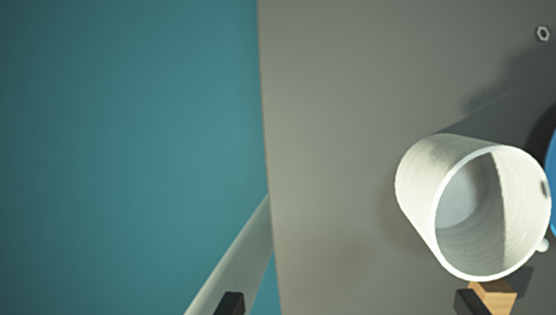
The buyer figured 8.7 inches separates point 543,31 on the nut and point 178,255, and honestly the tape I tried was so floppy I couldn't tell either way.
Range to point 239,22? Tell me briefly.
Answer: Point 239,22 sits 44.5 inches from the camera.
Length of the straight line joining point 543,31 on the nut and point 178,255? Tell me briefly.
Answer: Straight-line distance, point 543,31 on the nut to point 178,255: 52.6 inches.
